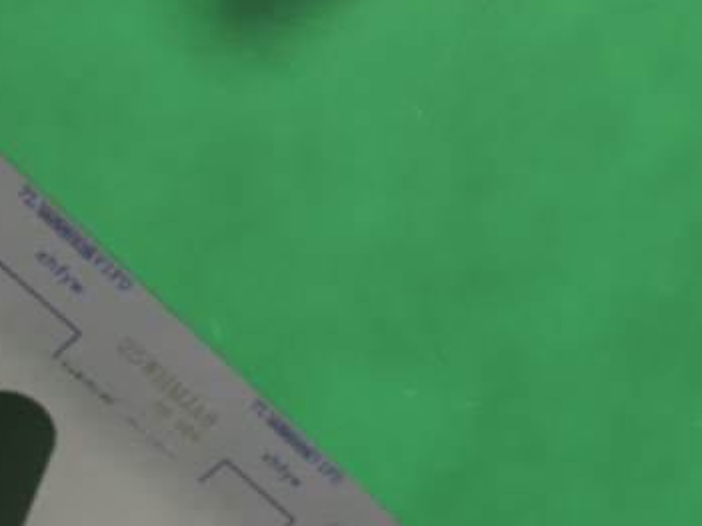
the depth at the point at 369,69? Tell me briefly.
About 0.309 m from the camera.
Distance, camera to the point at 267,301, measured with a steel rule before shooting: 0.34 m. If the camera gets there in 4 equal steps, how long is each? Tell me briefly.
It works out to 0.085 m.
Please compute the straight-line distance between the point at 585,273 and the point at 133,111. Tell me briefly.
0.165 m
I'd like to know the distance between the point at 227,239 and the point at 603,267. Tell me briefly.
It comes to 0.133 m.
